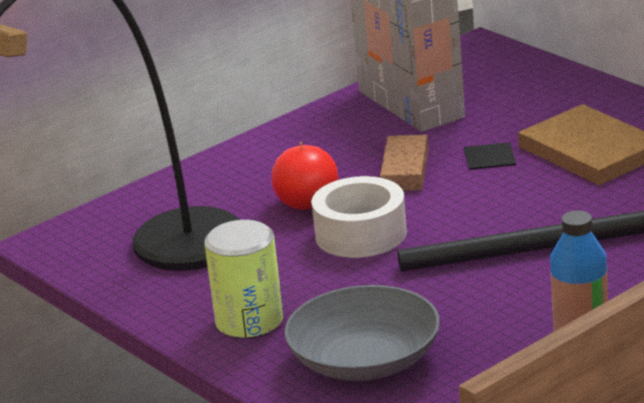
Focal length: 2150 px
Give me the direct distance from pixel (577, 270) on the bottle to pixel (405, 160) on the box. 0.5 meters
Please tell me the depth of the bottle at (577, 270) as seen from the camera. 2.2 meters
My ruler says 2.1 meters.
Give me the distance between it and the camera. 2.1 meters
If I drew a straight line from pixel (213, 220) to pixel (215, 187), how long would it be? 0.1 meters
